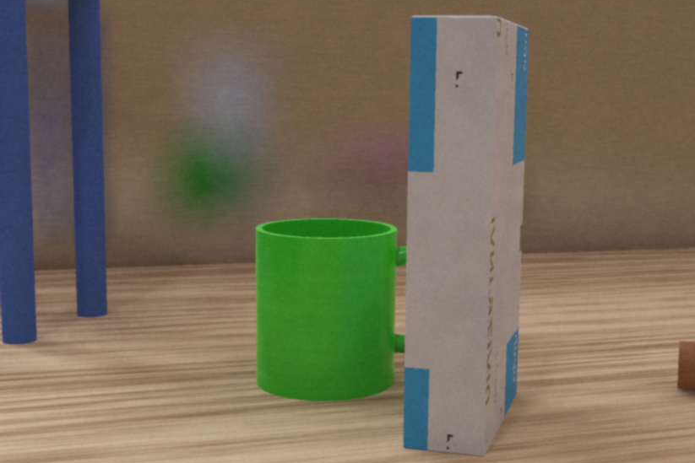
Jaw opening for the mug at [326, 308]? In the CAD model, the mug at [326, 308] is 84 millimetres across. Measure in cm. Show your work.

True size ≈ 8.4 cm (given)
No estimate is needed, so the answer is 8.4 cm.
